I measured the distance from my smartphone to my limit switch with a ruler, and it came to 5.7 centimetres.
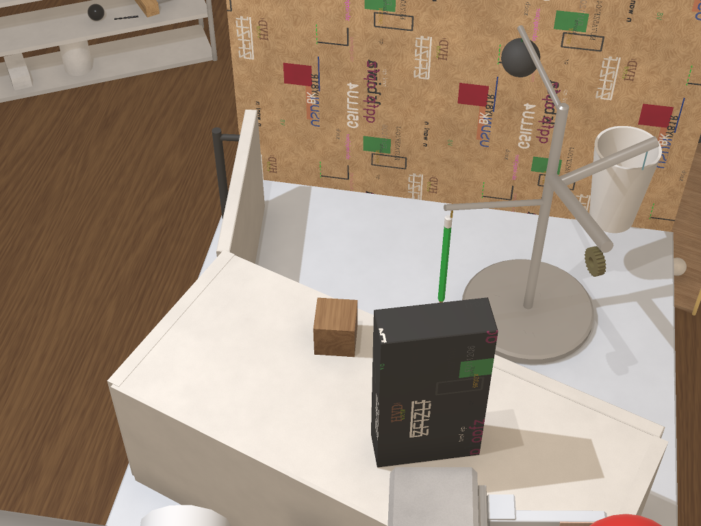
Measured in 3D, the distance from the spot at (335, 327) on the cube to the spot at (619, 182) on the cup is 36.9 centimetres.
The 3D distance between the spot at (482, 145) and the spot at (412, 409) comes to 58.7 centimetres.
